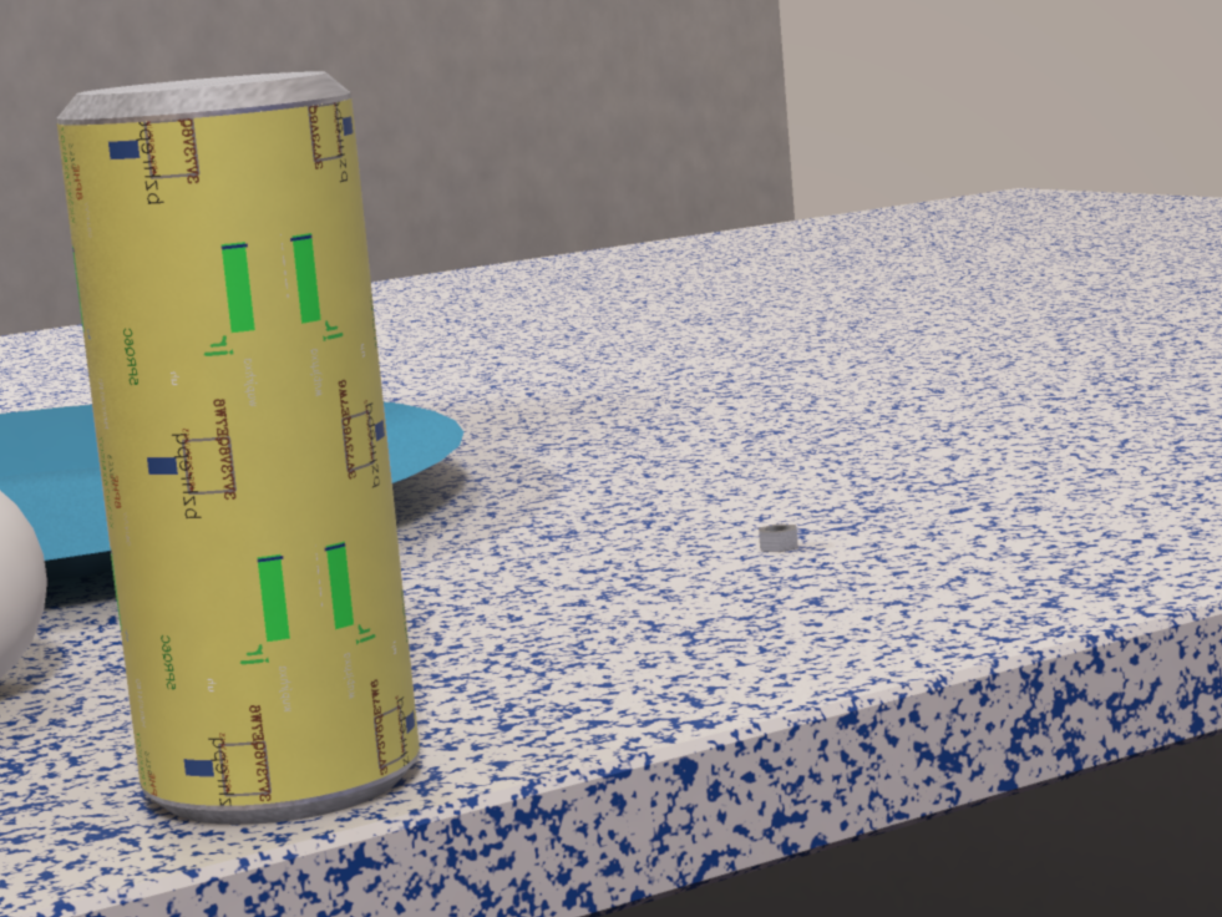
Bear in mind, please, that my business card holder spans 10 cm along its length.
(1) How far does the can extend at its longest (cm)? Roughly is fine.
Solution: Roughly 13 cm at its longest.
